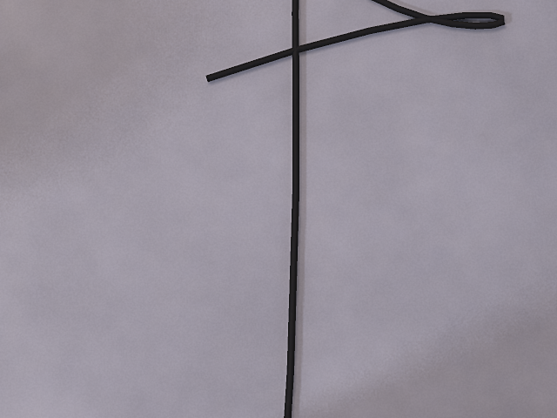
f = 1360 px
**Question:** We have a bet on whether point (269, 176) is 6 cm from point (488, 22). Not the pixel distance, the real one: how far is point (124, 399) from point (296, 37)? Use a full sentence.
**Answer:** The distance from point (124, 399) to point (296, 37) is 17 cm.

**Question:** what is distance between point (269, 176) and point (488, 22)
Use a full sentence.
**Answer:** The 3D distance between point (269, 176) and point (488, 22) comes to 12 cm.

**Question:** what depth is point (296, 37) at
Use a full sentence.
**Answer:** The depth of point (296, 37) is 60 cm.

